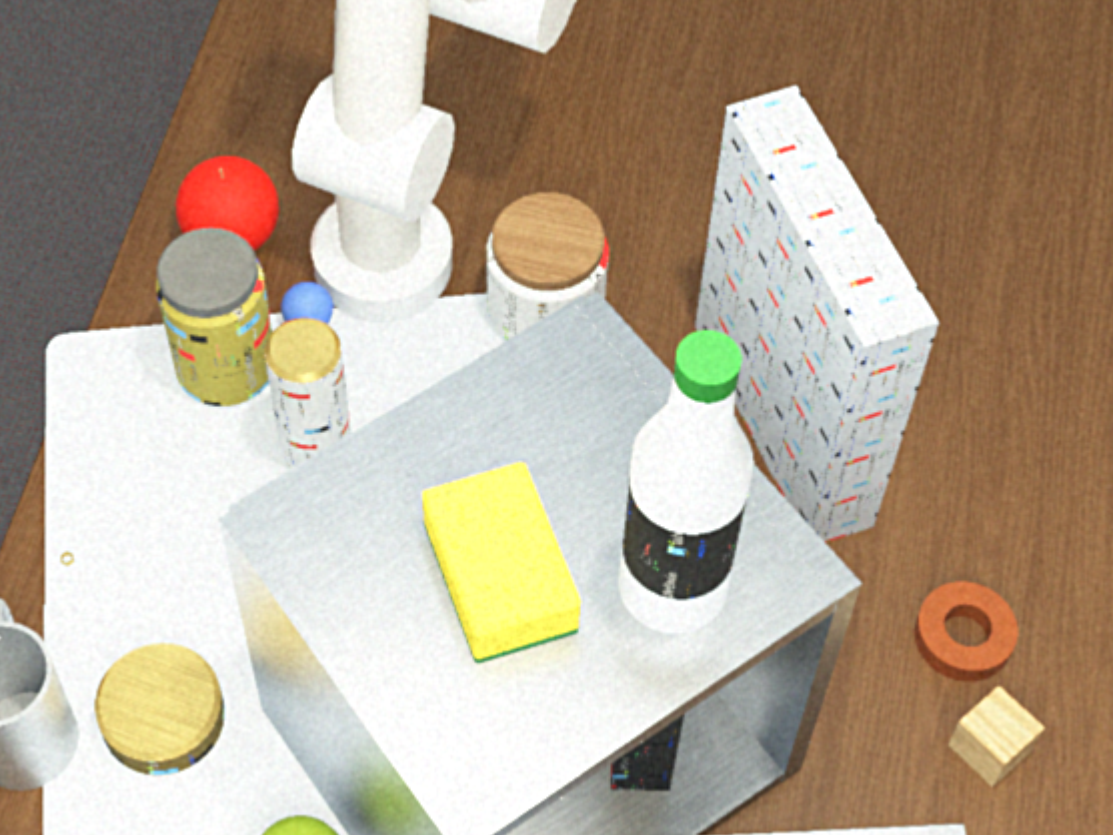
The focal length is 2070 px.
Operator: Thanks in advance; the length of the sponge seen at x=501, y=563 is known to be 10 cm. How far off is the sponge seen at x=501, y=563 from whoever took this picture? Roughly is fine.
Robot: 114 cm
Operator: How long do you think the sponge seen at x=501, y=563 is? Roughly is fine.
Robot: 10 cm
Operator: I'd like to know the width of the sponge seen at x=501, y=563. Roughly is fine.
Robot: 7 cm
